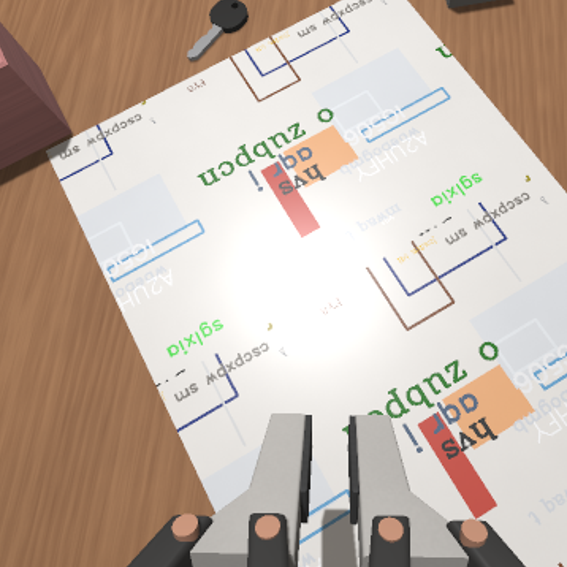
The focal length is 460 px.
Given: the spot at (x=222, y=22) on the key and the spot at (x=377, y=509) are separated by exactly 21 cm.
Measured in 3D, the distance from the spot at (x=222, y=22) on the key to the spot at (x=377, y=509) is 21 cm.
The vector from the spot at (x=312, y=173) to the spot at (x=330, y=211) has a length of 1.8 cm.
